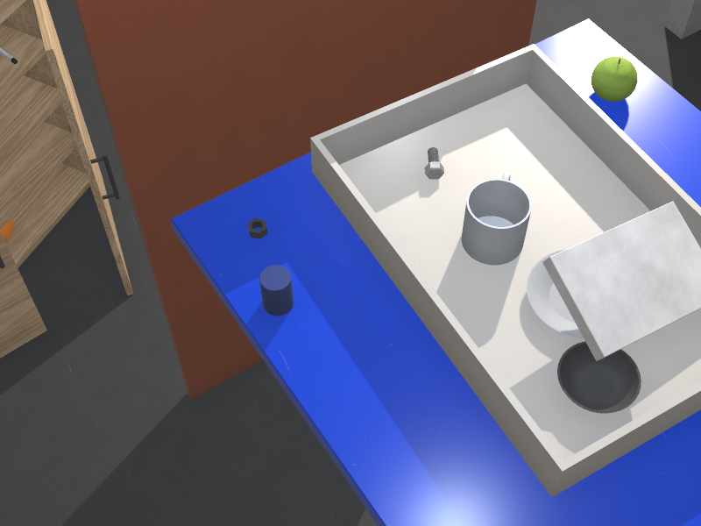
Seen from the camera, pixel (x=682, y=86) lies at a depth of 105.1 inches.
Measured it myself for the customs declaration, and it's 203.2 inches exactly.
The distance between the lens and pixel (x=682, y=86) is 203.2 inches.
